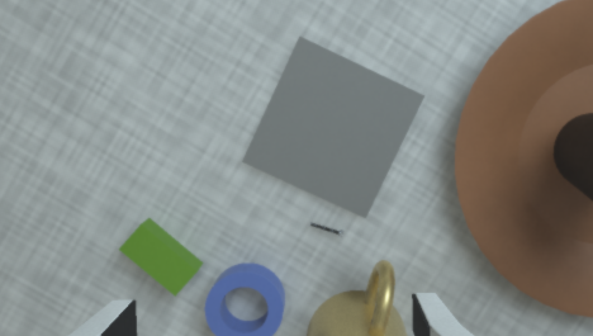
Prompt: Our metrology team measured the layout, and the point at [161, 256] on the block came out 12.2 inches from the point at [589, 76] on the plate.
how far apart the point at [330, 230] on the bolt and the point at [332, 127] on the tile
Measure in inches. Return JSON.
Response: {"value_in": 2.8}

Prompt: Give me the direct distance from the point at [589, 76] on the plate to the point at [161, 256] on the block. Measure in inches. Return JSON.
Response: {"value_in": 12.2}

